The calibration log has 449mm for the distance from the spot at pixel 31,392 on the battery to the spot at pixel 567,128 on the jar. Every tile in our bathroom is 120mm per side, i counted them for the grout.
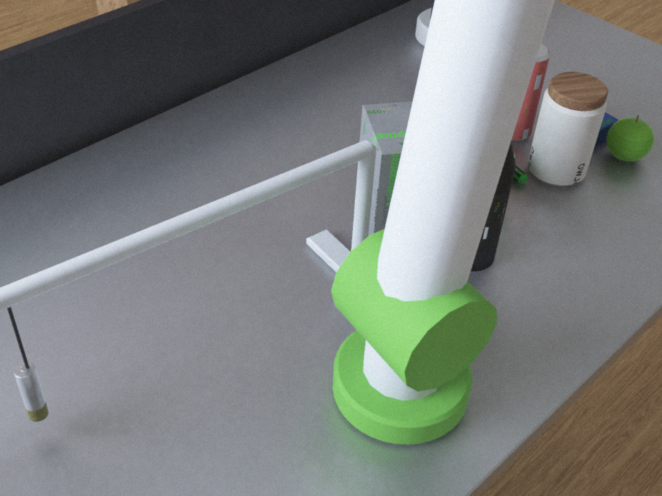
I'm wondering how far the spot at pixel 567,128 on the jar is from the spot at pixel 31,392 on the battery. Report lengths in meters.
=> 0.449 m
